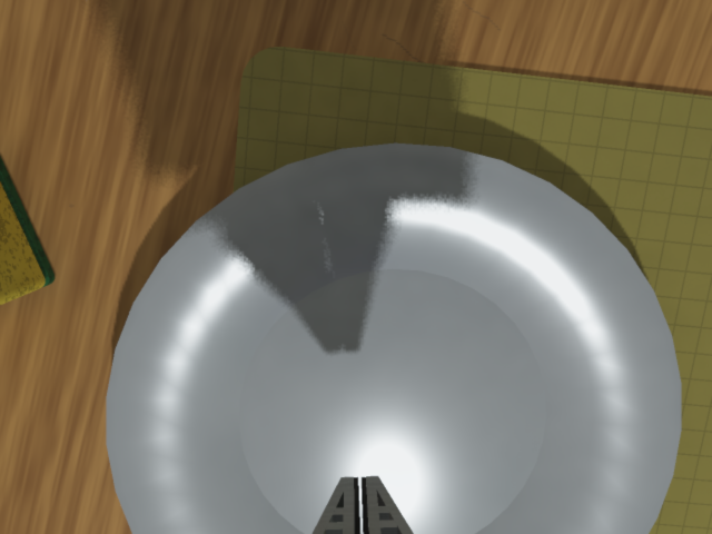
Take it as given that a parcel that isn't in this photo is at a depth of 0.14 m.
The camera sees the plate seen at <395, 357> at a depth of 0.21 m.
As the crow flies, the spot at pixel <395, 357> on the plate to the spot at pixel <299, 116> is 0.091 m.
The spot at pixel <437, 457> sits 0.217 m from the camera.
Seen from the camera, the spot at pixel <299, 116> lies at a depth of 0.198 m.
